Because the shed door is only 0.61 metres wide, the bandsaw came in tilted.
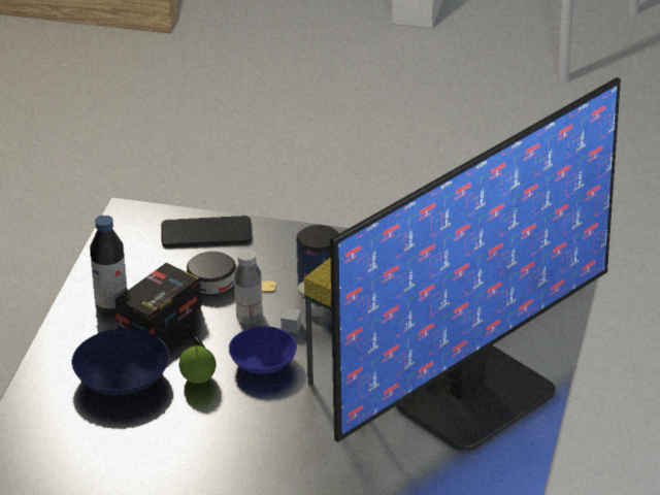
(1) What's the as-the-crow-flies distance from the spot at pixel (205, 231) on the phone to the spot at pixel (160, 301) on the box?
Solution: That's roughly 0.29 metres.
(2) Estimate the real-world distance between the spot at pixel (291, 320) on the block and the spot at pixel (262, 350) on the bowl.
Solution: I'd say 0.07 metres.
